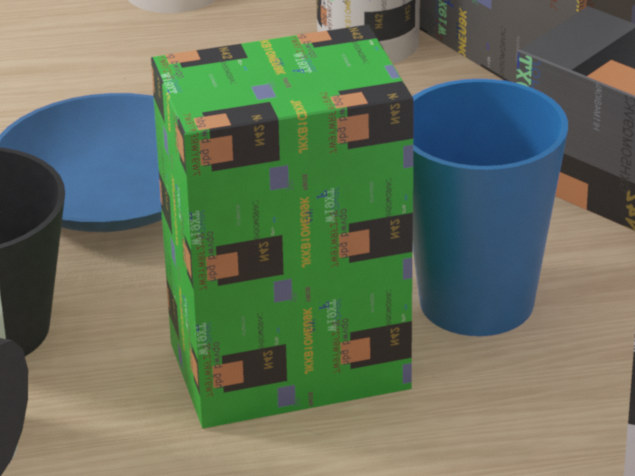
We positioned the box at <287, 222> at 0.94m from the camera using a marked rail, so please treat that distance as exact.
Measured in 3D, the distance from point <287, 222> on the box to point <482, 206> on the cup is 0.099m.
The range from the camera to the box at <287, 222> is 0.94m.
